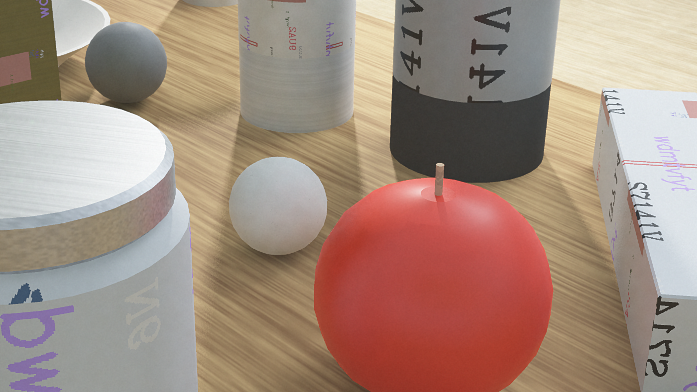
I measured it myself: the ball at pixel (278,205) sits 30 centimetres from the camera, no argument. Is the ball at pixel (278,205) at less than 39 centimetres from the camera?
Yes.
